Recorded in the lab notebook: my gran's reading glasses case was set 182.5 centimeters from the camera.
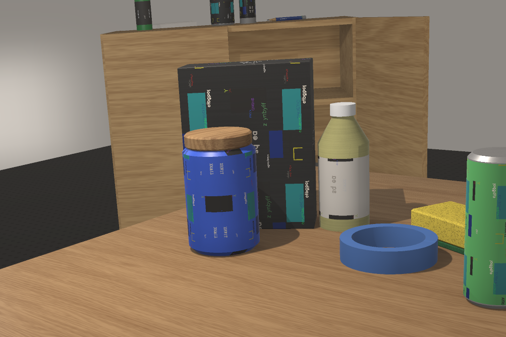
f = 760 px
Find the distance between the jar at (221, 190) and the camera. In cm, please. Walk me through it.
True size ≈ 8.0 cm
Endpoints: (185, 193), (256, 189)
Size in pixels = √((256 − 185)² + (193 − 189)²) = 71 px
Depth = focal length × true size / size in pixels = 760 × 8.0 / 71 = 85.6 cm
